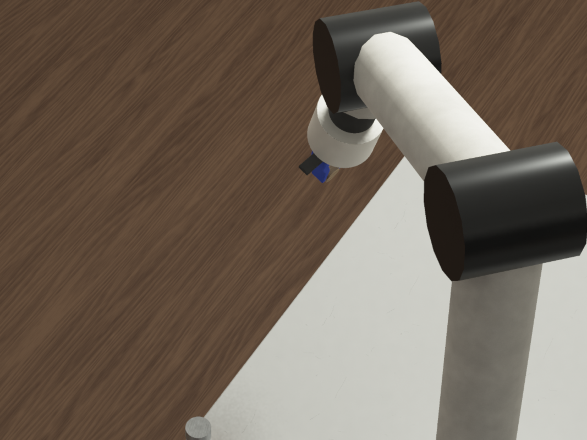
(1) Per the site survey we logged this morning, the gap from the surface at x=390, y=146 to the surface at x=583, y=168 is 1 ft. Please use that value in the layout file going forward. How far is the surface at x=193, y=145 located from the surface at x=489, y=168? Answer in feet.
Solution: Approximately 5.3 ft
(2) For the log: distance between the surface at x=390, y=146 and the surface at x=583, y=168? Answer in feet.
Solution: 1 ft
